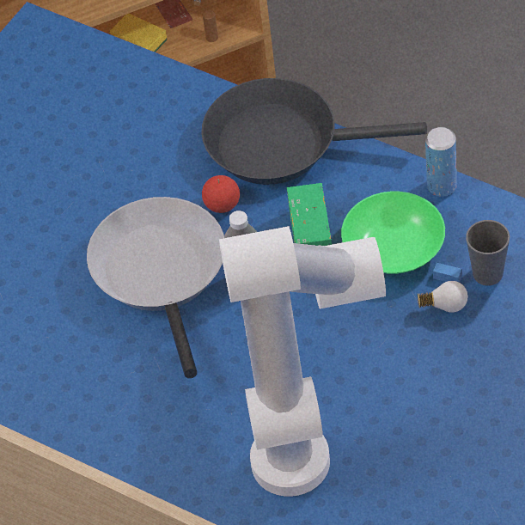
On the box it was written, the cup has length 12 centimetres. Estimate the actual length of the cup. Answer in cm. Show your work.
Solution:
Actual size = 12.0 cm, as given
Answer: 12.0 cm
